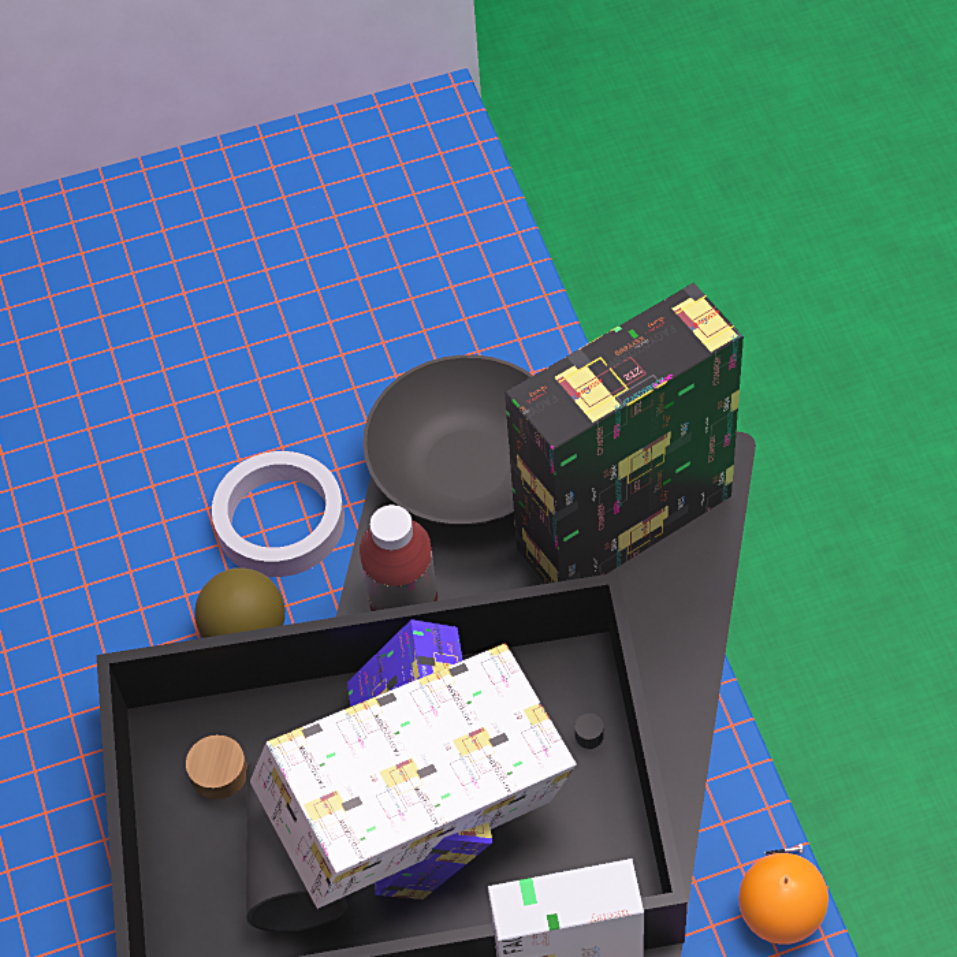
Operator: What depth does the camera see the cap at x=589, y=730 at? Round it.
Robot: Roughly 1.7m from the viewpoint.
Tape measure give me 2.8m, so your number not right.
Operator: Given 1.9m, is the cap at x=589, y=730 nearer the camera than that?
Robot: nope
